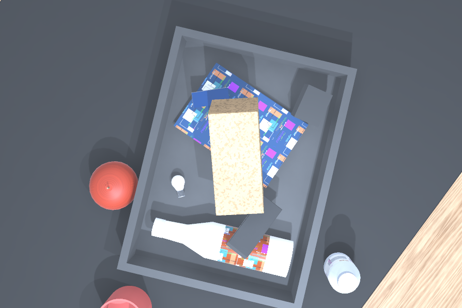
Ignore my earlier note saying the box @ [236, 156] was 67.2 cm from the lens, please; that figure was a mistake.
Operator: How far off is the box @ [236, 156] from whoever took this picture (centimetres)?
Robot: 93.7 cm.
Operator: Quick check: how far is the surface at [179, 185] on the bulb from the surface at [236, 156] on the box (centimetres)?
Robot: 17.4 cm.
